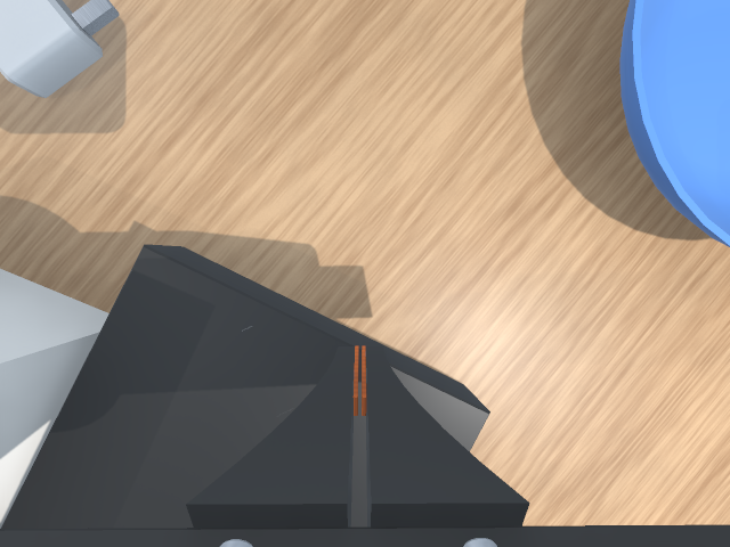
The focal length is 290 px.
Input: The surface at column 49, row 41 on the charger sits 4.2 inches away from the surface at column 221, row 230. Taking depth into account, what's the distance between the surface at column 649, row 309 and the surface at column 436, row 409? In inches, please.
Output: I get 6.2 inches.
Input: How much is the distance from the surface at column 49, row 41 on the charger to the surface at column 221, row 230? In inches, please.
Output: Straight line: 4.2 inches.
